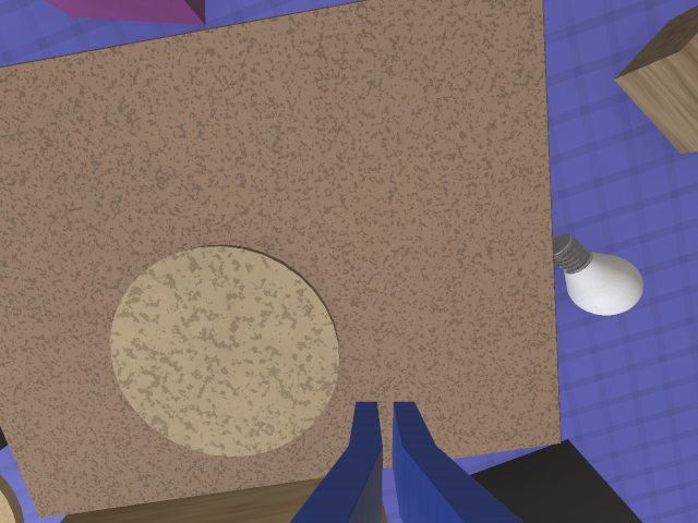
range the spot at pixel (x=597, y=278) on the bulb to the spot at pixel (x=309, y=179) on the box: 12cm
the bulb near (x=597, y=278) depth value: 13cm
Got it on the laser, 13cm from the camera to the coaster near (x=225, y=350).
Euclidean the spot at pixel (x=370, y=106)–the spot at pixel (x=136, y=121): 8cm
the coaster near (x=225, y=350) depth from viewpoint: 13cm
